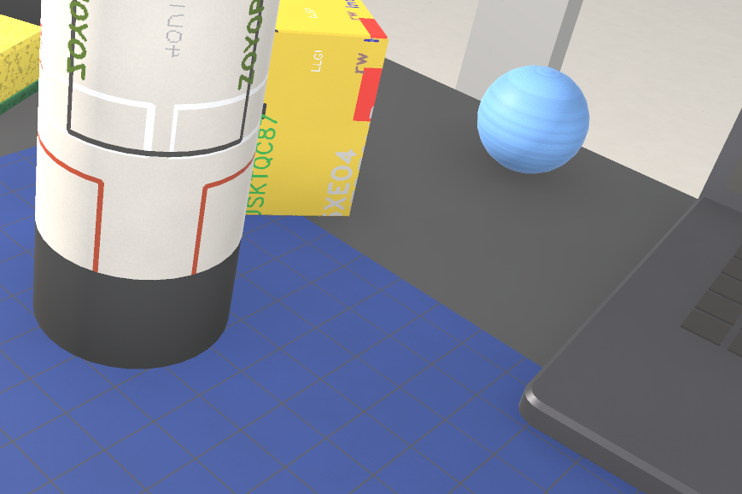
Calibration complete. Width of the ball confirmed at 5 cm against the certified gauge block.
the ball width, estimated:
5 cm
